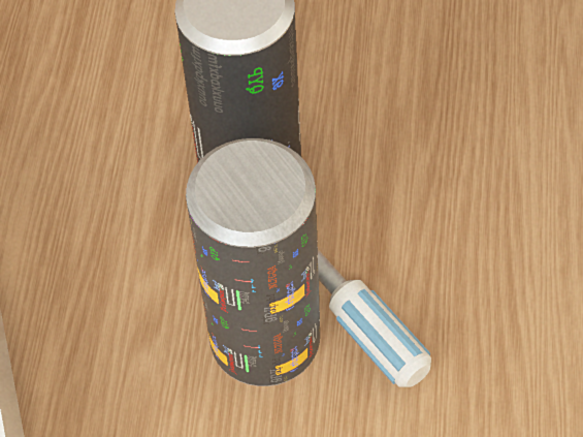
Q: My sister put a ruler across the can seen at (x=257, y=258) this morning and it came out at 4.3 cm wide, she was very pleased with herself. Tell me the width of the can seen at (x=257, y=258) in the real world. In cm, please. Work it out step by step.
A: True size = 4.3 cm (given)
Answer: 4.3 cm
